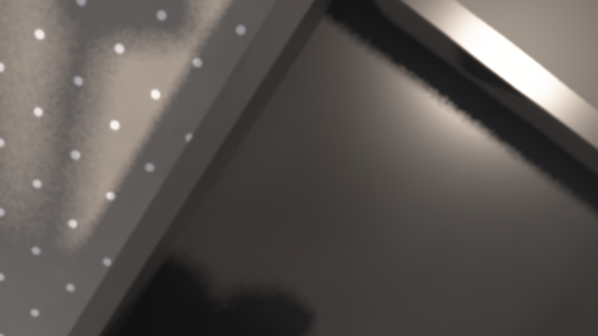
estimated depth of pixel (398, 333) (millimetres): 226
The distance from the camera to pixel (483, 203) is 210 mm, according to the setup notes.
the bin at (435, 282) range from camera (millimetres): 220
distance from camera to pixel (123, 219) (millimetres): 227
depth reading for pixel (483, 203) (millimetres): 210
